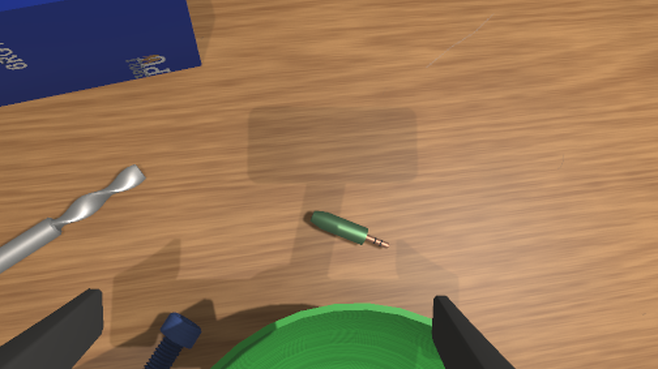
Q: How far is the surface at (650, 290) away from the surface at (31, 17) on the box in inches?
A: 13.8
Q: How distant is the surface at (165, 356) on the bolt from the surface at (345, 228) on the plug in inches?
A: 4.4
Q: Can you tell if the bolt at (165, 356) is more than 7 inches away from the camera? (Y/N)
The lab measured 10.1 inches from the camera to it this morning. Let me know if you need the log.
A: Y
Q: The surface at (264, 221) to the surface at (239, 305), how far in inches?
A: 1.8
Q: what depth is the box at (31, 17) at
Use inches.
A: 8.1
